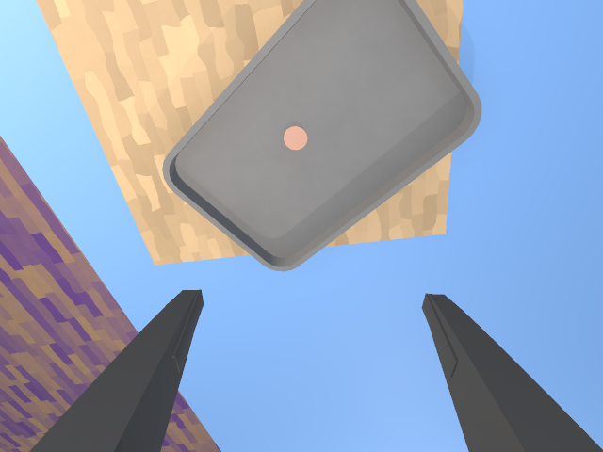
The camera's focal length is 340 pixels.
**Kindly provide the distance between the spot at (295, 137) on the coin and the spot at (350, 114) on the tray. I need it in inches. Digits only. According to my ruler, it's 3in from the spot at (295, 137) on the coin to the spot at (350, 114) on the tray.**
3

